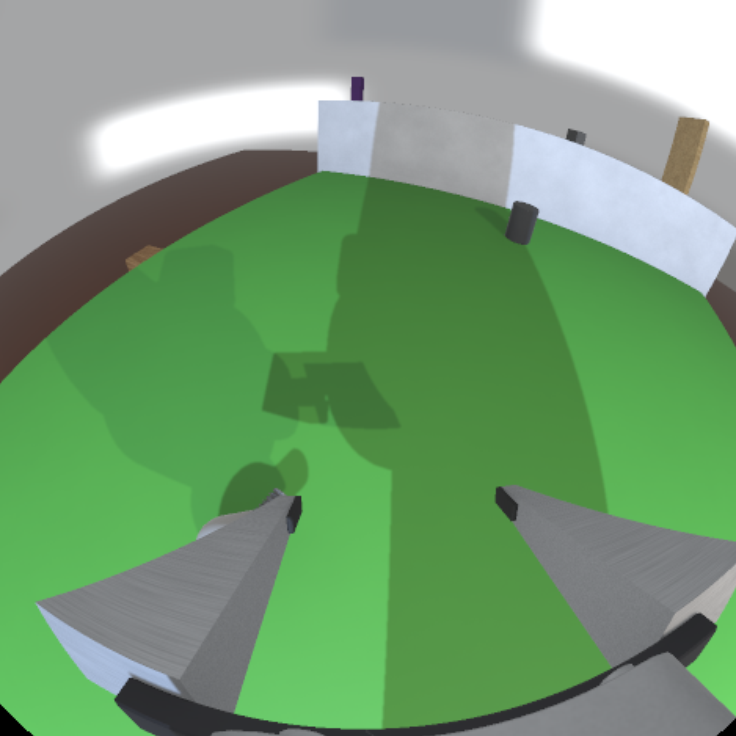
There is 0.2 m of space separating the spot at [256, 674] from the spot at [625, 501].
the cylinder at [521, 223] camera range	0.318 m.
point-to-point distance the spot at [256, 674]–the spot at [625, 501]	0.2 m.
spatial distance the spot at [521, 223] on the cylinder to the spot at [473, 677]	0.397 m.
